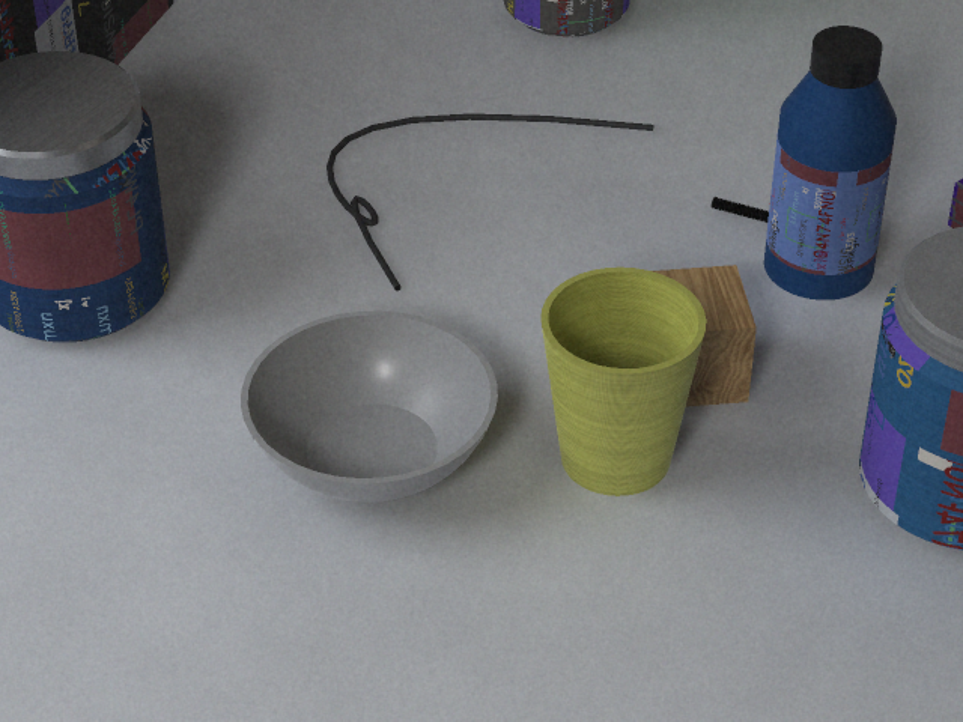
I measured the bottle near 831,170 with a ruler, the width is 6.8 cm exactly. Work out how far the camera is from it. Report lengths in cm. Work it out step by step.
Real span = 6.8 cm, as given
Edge pixels: (775, 154), (888, 170)
Span in pixels = √((888 − 775)² + (170 − 154)²) = 114 px
Focal length ≈ 2160 px
Distance from the camera = focal length × real span ÷ span in pixels = 2160 × 6.8 ÷ 114 = 128.8 cm
